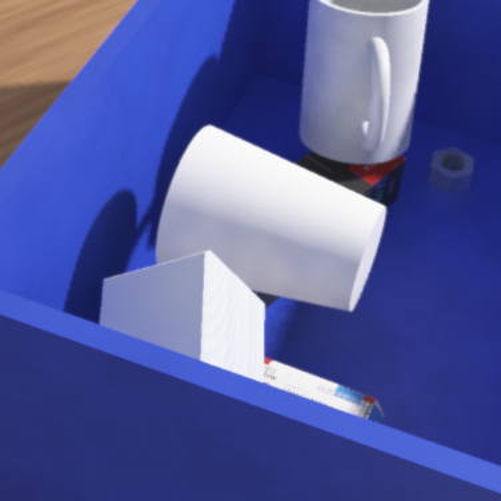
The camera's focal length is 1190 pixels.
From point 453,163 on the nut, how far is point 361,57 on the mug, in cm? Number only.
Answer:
13.5
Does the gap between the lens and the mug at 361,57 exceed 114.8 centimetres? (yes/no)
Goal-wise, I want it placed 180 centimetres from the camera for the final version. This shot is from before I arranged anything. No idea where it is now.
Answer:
no
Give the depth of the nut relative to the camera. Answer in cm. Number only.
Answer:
76.7
